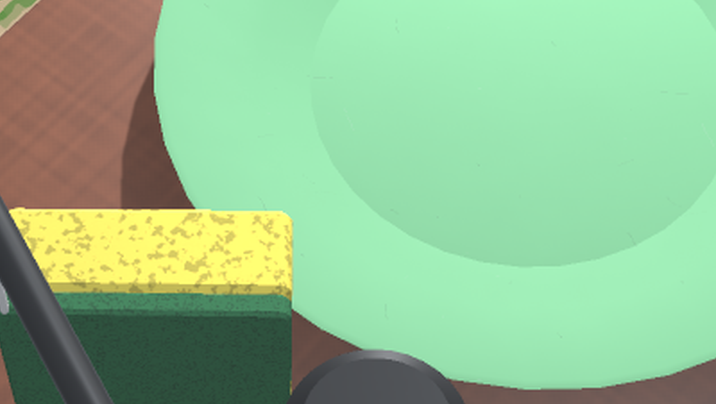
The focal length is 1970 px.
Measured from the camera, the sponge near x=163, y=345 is 468 millimeters away.
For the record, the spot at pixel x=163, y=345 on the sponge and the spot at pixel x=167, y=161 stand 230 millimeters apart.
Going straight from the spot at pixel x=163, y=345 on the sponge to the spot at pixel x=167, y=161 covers 230 millimeters.
